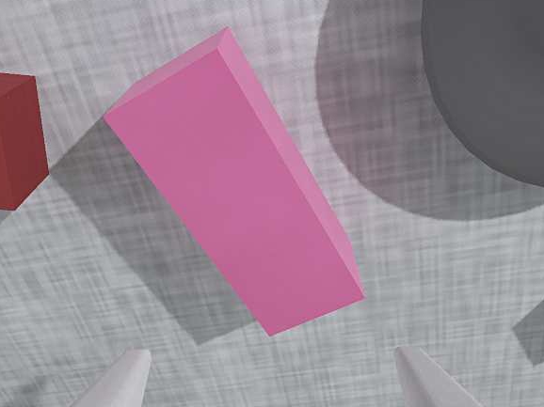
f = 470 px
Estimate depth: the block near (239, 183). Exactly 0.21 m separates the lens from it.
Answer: 0.21 m.
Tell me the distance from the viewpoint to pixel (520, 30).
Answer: 0.224 m.
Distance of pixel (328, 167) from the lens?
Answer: 0.264 m.
